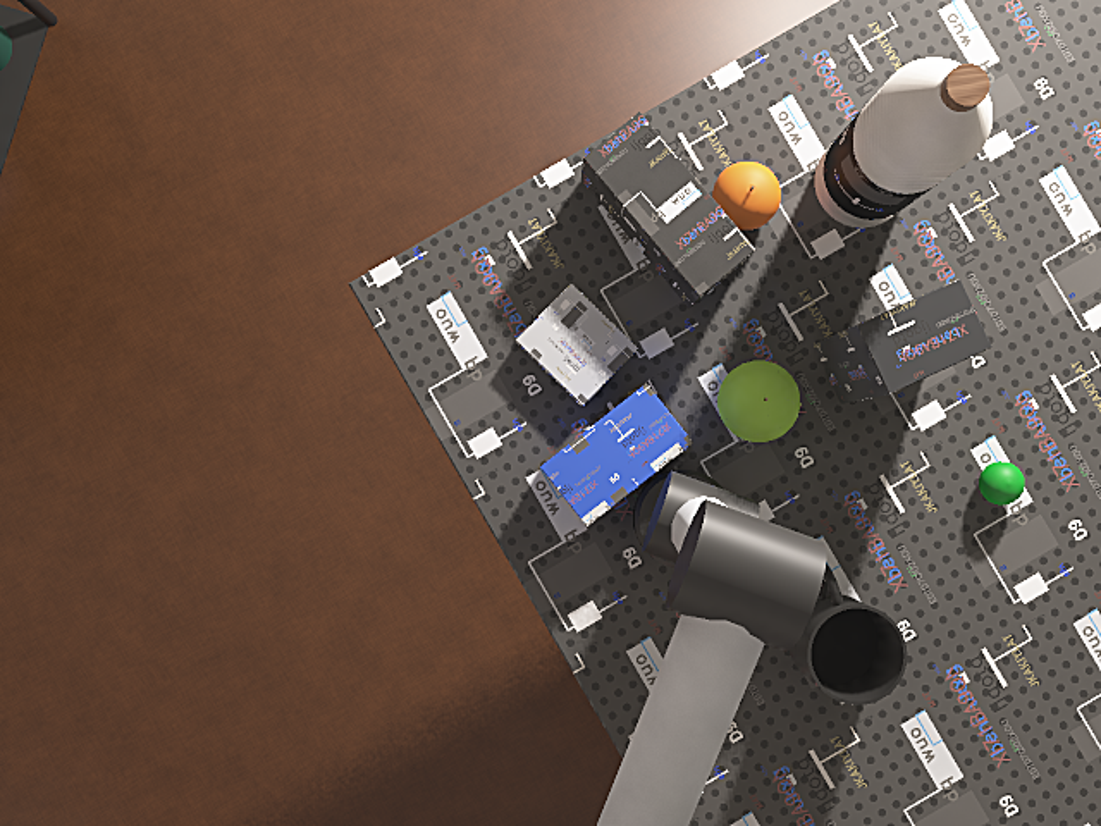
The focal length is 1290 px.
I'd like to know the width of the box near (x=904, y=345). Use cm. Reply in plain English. 5.9 centimeters wide.
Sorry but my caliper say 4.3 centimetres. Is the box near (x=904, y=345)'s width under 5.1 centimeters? yes
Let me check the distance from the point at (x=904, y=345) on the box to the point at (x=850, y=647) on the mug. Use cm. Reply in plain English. I get 22.9 centimeters.
